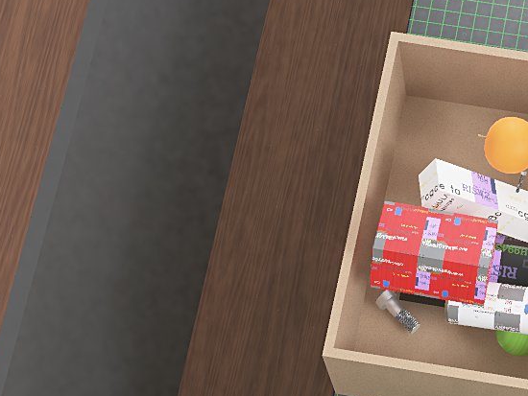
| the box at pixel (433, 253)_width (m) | 0.13 |
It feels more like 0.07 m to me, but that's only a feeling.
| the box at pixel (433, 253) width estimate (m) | 0.13 |
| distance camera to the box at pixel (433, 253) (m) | 2.2 |
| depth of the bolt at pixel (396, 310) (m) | 2.36 |
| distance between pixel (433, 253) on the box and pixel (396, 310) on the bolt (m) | 0.19 |
